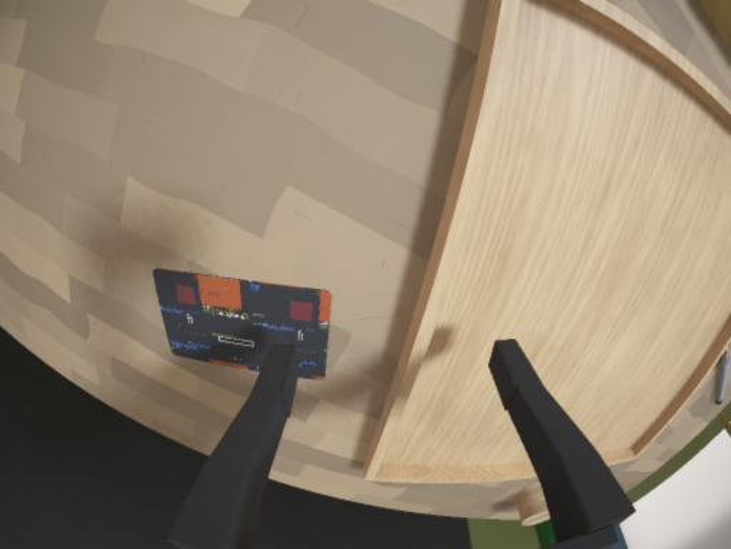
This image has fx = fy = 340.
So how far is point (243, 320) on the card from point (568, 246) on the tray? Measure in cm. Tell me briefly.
Around 14.8 cm, point to point.
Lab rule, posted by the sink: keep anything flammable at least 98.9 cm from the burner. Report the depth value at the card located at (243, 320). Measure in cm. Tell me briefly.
About 14.6 cm from the camera.
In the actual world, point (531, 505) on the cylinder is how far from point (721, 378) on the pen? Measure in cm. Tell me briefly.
My estimate is 22 cm.
